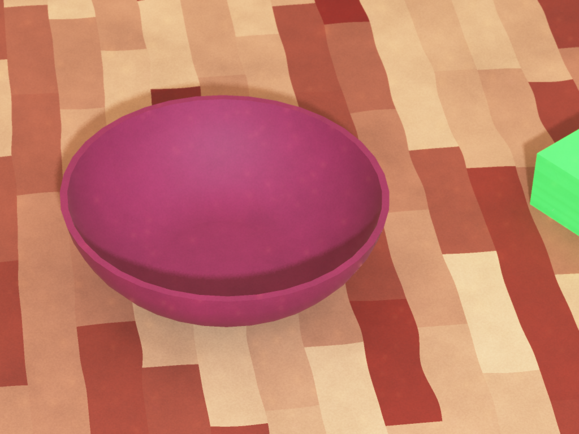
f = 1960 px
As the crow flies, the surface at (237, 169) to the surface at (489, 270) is 11.8 cm.
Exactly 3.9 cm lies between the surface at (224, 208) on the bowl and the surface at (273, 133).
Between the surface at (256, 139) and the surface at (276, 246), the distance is 5.2 cm.
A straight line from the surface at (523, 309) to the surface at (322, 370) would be 9.2 cm long.
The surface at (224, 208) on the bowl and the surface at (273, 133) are 3.9 cm apart.
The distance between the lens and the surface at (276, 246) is 82.9 cm.
